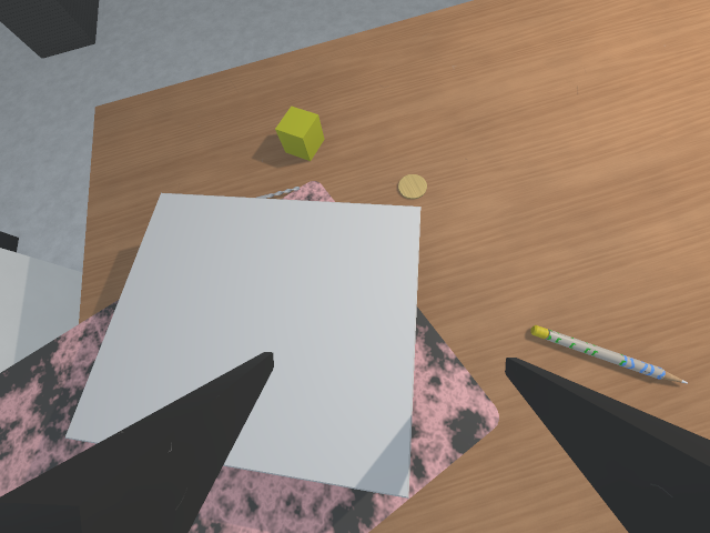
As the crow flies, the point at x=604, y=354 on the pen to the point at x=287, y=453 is 7.8 inches.
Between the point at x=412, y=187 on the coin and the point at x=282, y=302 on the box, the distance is 5.8 inches.
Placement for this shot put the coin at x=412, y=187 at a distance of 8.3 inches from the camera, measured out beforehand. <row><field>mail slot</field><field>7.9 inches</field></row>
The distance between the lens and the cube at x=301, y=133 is 8.2 inches.
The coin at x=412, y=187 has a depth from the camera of 8.3 inches.
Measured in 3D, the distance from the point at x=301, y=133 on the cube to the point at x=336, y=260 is 4.7 inches.
